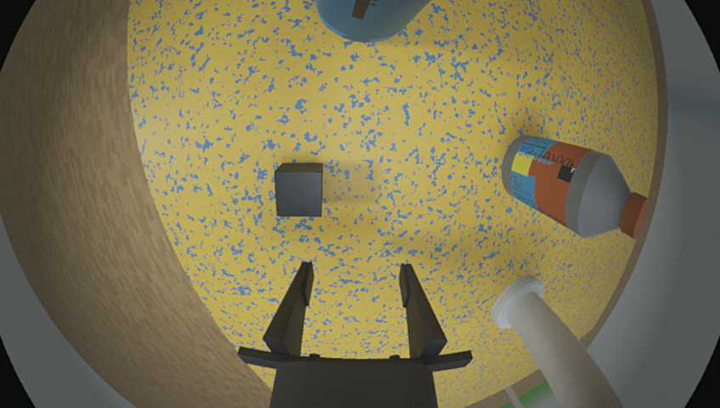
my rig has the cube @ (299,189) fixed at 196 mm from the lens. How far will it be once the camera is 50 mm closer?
146 mm
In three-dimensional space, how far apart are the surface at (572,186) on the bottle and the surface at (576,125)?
about 211 mm
